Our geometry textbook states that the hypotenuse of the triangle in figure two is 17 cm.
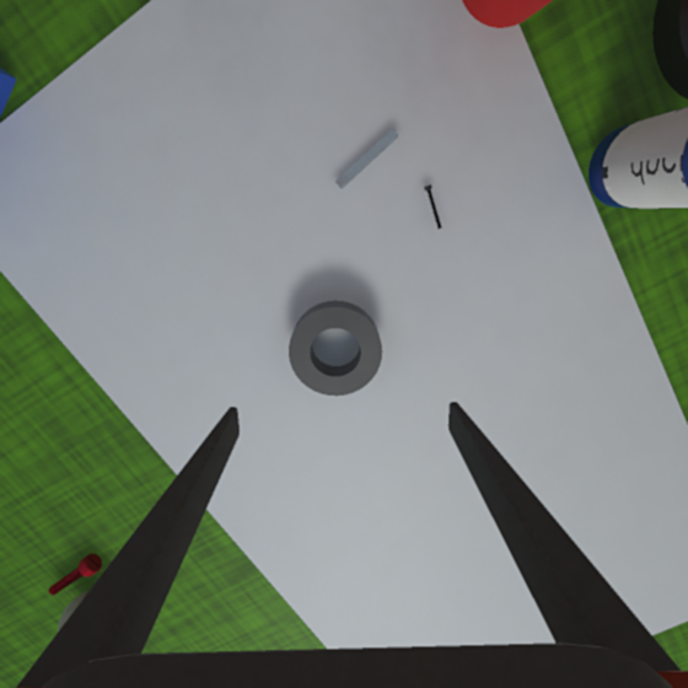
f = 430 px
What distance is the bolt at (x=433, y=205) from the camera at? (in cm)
The z-distance from the camera to the bolt at (x=433, y=205) is 25.4 cm.
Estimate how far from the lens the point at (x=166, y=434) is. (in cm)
Along the camera's viewing axis, the point at (x=166, y=434) is 30.4 cm out.
